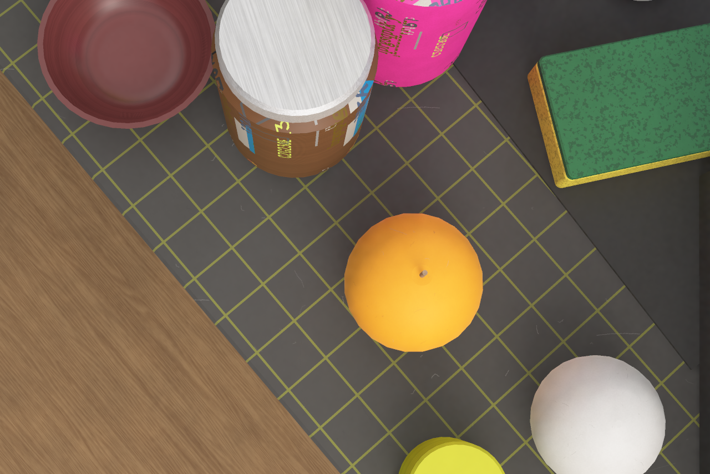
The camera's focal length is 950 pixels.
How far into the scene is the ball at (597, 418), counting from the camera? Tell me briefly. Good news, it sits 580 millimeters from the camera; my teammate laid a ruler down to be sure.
According to the information above, 580 millimeters.
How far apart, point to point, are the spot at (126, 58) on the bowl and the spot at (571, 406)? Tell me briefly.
Straight line: 388 millimeters.
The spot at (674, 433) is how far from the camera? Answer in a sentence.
It's 666 millimeters away.
